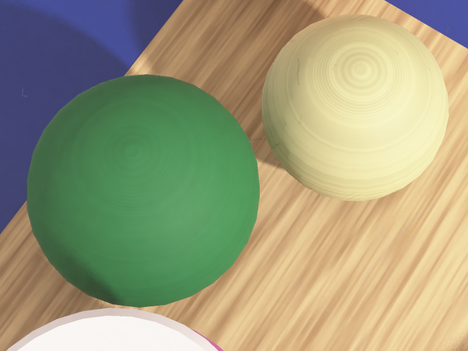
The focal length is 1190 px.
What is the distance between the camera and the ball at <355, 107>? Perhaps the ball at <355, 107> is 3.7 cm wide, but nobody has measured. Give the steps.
Physical span ≈ 5.5 cm
Edges: (261, 107), (448, 107)
Span in pixels = 448 - 261 = 187 px
Distance from the camera = focal length · physical span / span in pixels = 1190 · 5.5 / 187 = 35.0 cm
